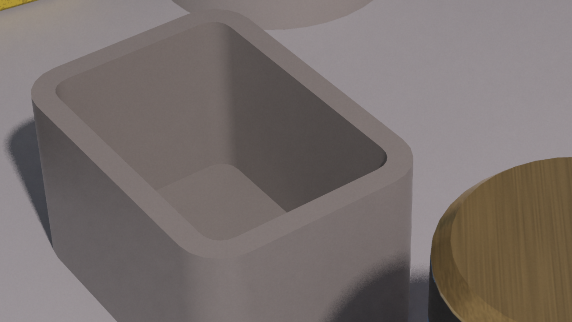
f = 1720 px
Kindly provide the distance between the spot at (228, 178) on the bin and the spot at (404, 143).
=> 9.6 centimeters.
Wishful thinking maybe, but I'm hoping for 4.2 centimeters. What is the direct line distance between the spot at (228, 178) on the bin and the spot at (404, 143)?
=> 9.6 centimeters.
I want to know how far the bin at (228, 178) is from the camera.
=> 56.4 centimeters.
